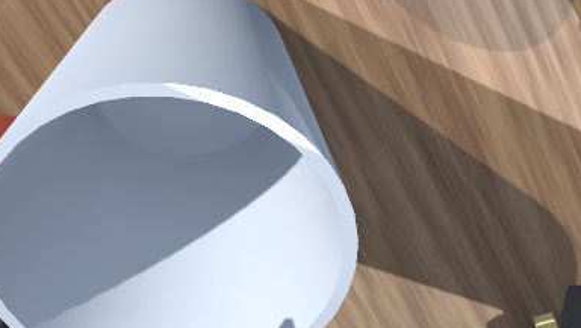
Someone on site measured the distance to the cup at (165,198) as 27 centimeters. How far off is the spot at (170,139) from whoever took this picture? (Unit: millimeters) It's 280 millimetres away.
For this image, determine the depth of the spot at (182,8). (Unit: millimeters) The camera is 228 millimetres from the spot at (182,8).
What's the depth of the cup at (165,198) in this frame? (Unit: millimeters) 270 millimetres from the camera.
